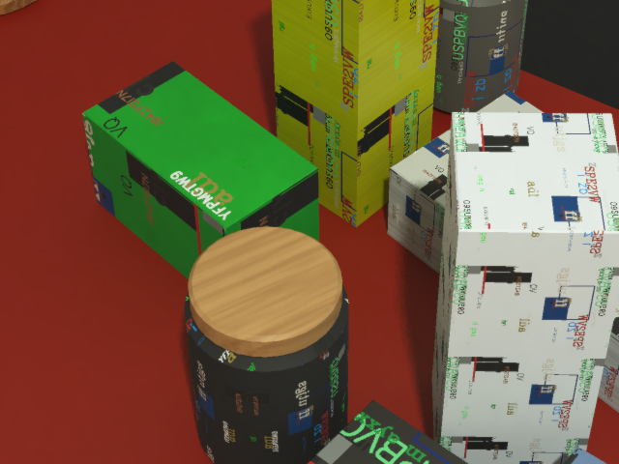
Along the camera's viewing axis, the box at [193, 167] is 82 centimetres out.
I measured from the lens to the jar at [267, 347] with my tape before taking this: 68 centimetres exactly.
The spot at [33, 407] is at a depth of 80 centimetres.
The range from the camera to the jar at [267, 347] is 68 centimetres.
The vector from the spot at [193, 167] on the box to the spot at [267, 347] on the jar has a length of 17 centimetres.
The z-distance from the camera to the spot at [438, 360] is 75 centimetres.
